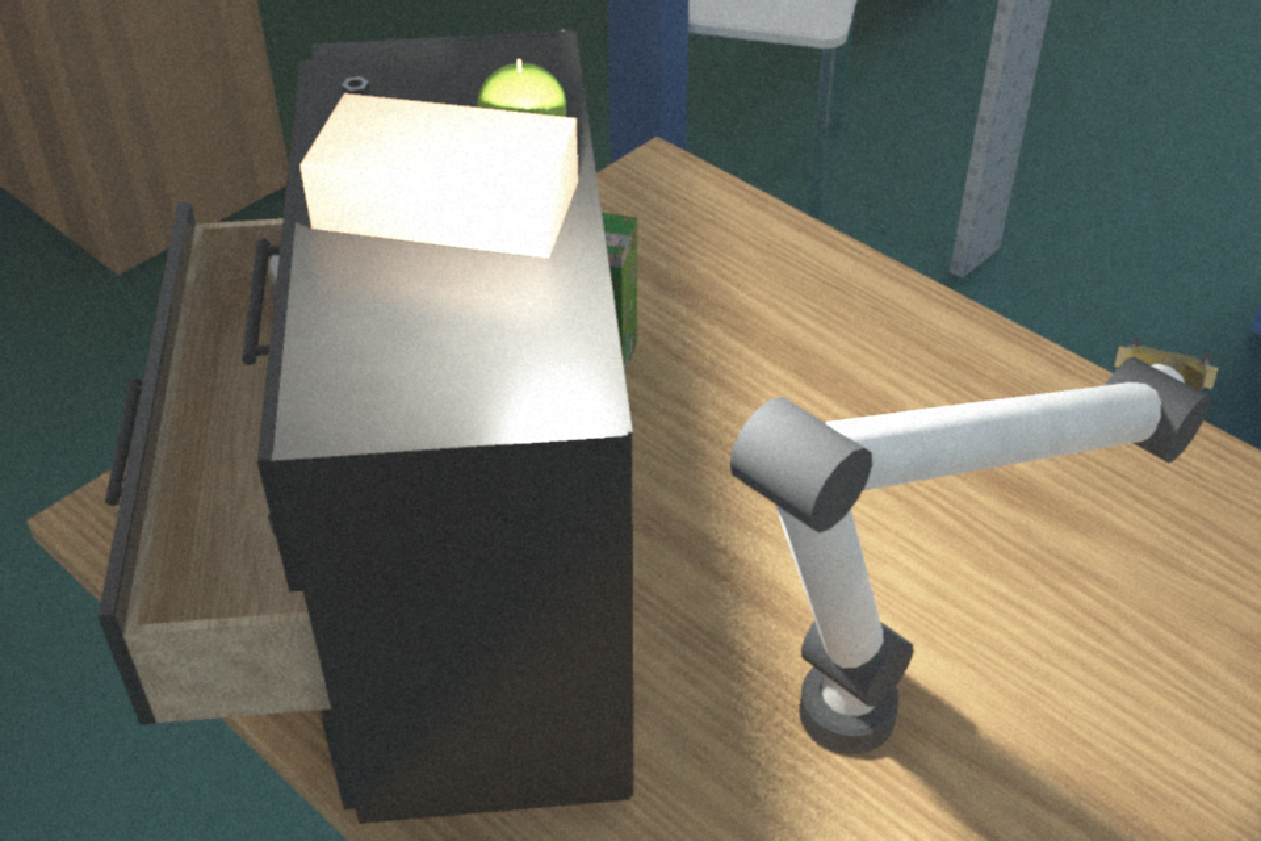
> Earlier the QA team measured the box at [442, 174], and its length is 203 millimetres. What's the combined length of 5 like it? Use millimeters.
1015 millimetres
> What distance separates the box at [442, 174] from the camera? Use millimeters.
roughly 1114 millimetres
